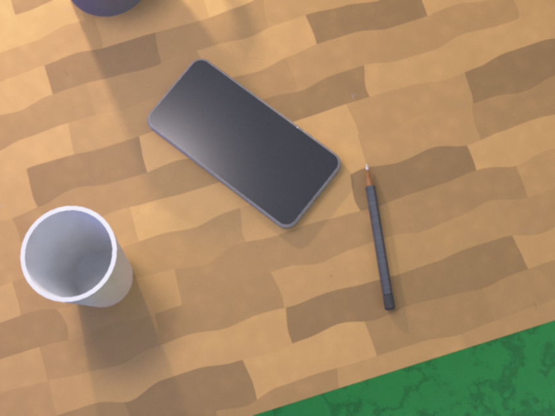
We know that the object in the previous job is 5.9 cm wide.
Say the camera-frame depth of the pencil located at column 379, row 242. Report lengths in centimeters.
78.3 cm.
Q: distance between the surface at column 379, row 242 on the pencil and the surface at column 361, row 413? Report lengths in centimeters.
70.4 cm.
